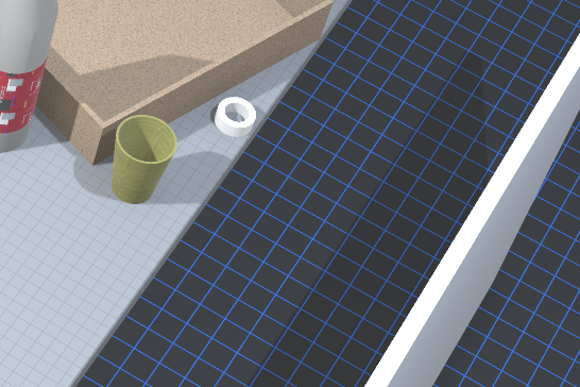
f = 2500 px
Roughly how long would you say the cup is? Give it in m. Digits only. 0.11
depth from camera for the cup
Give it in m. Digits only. 3.11
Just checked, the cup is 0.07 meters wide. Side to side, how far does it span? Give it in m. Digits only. 0.07
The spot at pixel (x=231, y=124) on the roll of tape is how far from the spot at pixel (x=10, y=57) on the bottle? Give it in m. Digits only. 0.38
